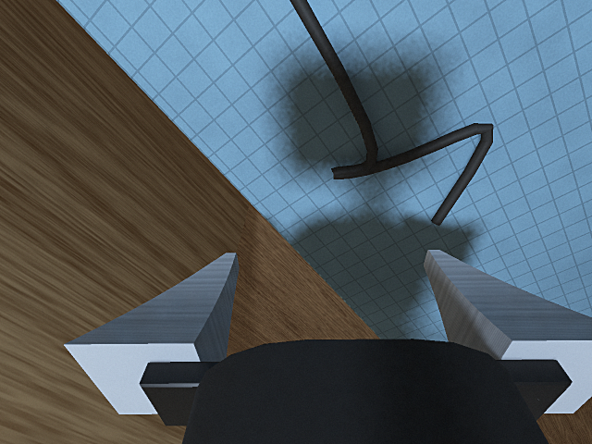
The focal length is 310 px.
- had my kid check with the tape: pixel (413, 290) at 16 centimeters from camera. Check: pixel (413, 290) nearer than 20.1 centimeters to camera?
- yes
